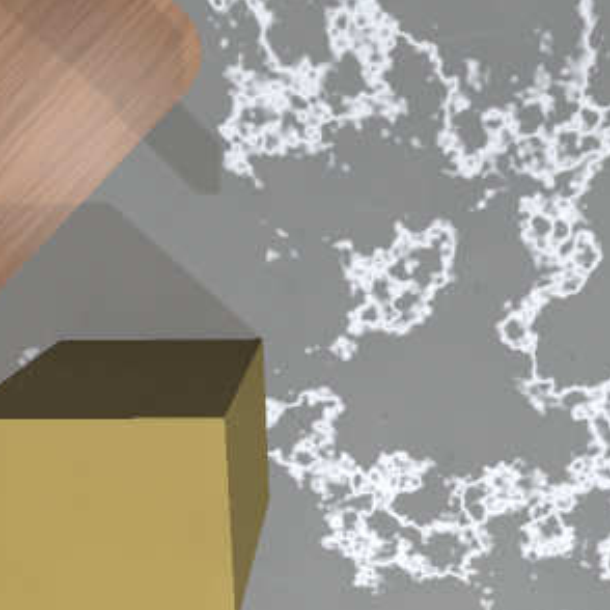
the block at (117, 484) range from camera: 20.8 centimeters
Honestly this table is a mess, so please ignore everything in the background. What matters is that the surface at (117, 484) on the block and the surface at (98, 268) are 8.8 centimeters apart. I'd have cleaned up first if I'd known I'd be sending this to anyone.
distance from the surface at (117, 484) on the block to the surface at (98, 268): 8.8 centimeters
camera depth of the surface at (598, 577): 28.5 centimeters
